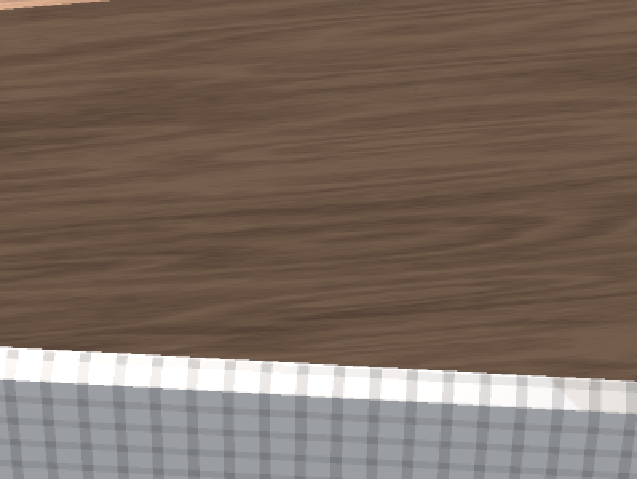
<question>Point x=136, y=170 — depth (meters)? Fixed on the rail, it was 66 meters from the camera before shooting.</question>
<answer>About 2.06 meters, going by the photo. Is 66 meters a typo?</answer>
